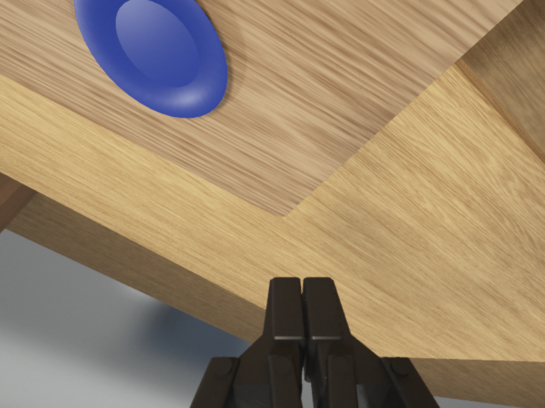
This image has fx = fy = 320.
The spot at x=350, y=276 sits 66.7 cm from the camera.
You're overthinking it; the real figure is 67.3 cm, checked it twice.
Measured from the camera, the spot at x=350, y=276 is 67.3 cm away.
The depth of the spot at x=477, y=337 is 72.8 cm.
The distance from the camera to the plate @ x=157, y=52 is 35.7 cm.
